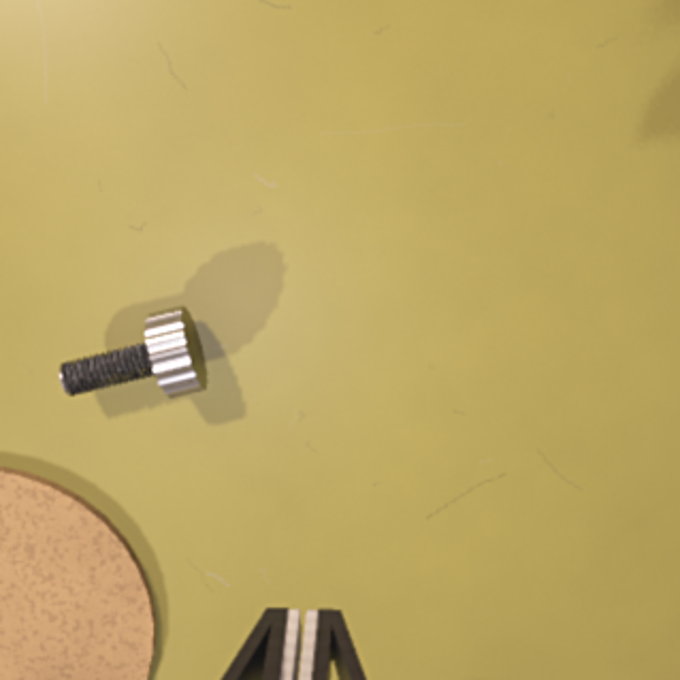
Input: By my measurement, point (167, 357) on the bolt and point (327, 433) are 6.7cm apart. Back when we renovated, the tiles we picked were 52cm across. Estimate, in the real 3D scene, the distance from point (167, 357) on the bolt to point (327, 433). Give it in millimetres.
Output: I get 67 mm.
